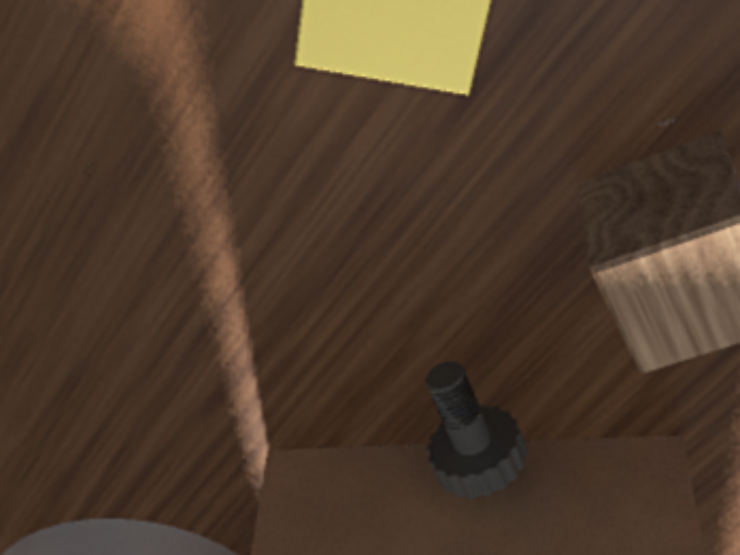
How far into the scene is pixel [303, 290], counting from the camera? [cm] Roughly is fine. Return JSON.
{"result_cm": 29}

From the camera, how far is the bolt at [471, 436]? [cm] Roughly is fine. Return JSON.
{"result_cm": 29}

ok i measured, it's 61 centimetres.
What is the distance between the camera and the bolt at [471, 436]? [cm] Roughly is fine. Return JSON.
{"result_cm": 61}

